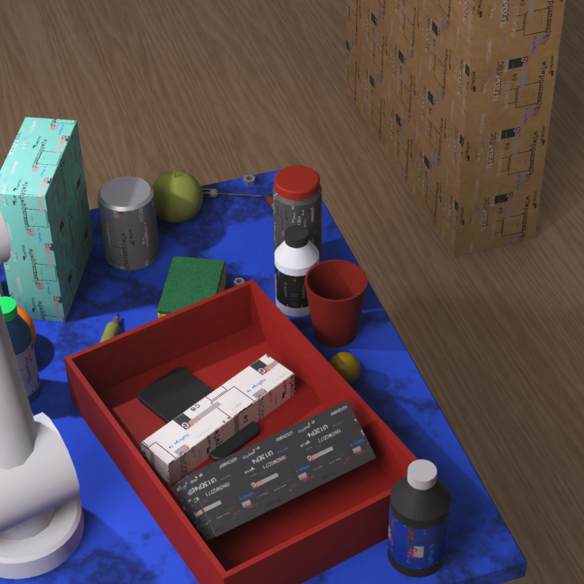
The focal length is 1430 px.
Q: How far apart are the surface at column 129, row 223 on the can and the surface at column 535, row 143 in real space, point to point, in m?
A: Roughly 1.34m.
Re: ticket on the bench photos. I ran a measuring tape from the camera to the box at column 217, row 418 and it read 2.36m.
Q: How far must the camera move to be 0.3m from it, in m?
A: 2.06m.
